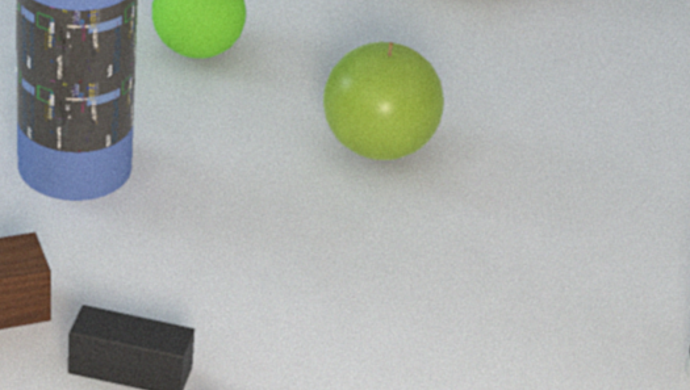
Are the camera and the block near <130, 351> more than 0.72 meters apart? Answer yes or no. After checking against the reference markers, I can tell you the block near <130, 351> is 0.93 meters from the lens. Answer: yes
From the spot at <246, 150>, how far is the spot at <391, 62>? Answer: 0.09 meters
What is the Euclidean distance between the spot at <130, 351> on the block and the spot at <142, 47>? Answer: 0.27 meters
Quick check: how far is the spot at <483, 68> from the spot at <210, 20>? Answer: 0.16 meters
